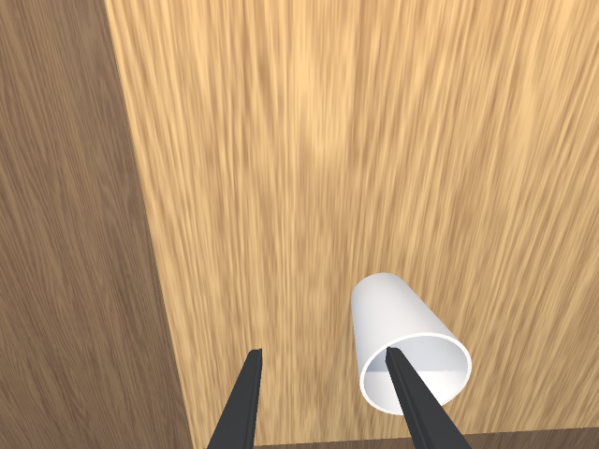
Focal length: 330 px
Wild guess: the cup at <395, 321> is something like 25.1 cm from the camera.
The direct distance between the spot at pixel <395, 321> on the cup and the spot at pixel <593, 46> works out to 26.6 cm.
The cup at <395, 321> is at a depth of 25.7 cm.
